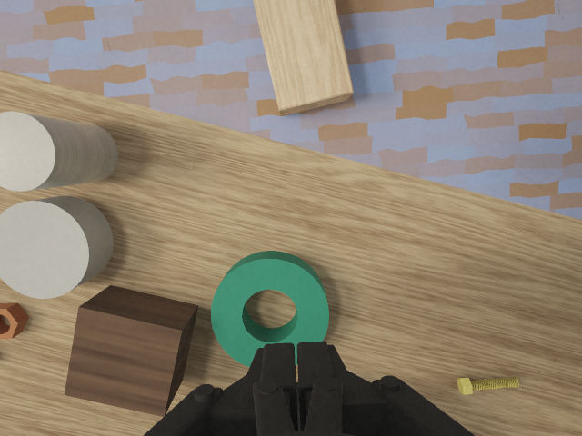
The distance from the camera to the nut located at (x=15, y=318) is 234 millimetres.
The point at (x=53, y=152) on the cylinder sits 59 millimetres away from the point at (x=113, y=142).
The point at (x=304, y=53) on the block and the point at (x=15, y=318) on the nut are 229 millimetres apart.
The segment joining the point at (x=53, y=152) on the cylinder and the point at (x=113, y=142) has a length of 59 millimetres.
